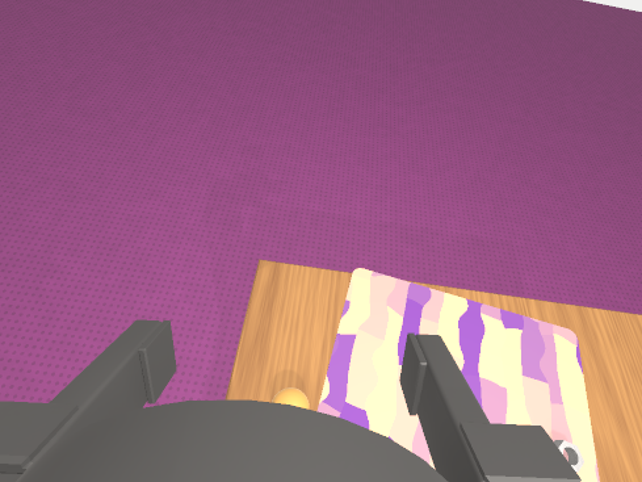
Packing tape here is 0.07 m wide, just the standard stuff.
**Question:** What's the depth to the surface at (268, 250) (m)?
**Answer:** 1.41

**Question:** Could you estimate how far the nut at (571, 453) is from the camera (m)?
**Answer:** 0.328

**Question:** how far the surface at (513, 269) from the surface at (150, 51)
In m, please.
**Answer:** 2.499

